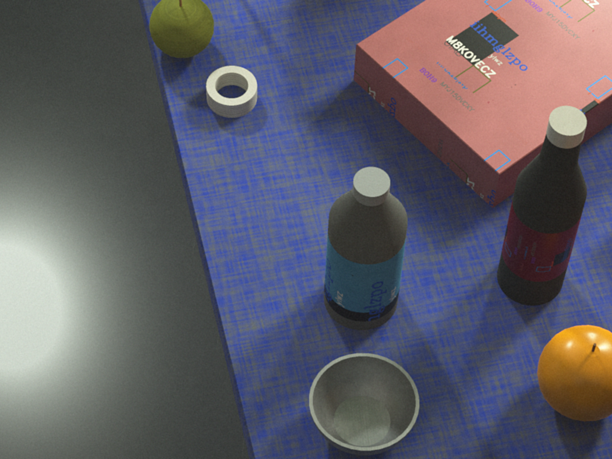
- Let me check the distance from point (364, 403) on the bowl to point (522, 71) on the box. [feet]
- 1.2ft
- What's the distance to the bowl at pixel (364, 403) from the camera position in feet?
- 4.9ft
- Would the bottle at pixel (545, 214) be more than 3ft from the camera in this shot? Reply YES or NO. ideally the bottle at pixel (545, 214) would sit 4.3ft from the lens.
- YES
